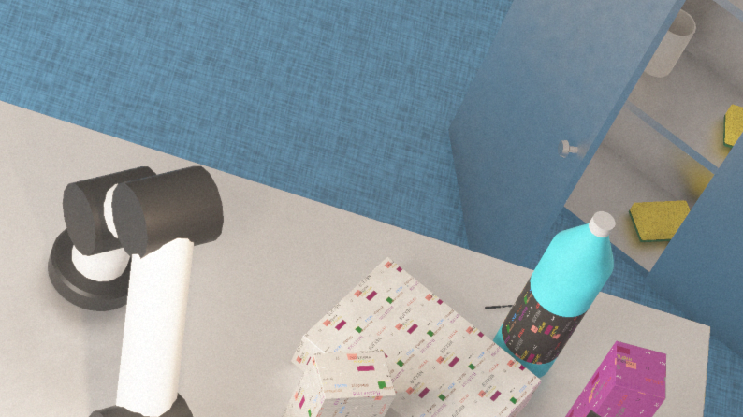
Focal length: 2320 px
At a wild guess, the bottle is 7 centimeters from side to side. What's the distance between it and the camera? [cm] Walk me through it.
Real size ≈ 8.6 cm
Opposite edges: (535, 270), (590, 306)
Size in the image = √((590 - 535)² + (306 - 270)²) = 66 px
Depth = focal length · real size / size in the image = 2320 · 8.6 / 66 = 302.3 cm
